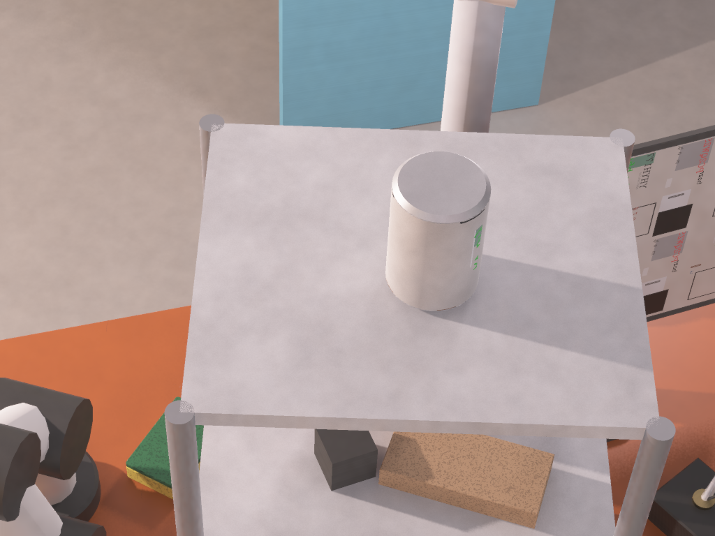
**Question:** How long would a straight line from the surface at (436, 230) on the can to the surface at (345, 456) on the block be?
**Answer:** ~10.2 inches

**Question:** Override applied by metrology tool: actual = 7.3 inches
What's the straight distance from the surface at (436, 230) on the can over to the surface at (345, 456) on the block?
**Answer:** 7.3 inches

